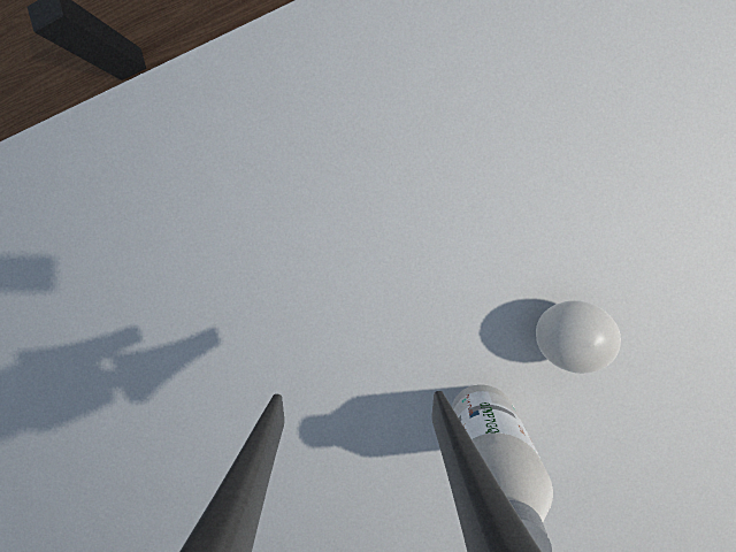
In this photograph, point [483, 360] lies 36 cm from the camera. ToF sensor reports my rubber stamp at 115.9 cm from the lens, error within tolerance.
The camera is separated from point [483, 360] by 36 cm.
